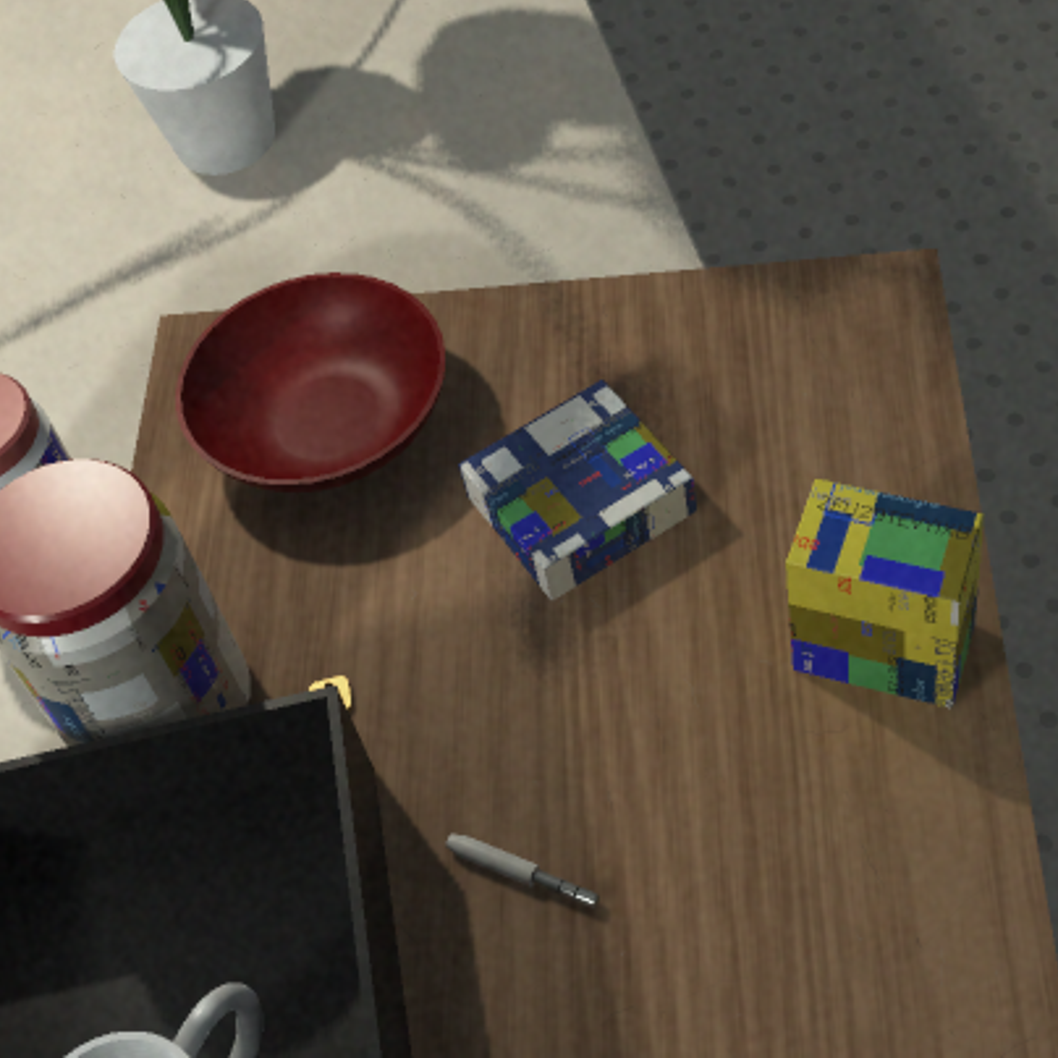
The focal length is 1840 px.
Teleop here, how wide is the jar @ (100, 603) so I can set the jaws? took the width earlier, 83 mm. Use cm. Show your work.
True size = 8.3 cm (as stated)
Answer: 8.3 cm
